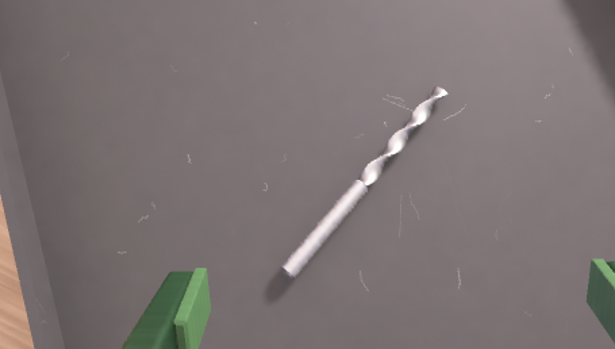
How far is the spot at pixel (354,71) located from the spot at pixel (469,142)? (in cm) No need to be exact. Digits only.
4

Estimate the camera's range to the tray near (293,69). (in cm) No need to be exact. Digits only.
18

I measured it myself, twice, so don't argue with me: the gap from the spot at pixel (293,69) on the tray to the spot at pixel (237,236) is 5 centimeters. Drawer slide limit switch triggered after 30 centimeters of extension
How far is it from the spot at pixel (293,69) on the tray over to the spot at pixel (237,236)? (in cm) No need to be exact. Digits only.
5

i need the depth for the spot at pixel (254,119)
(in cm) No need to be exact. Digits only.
17

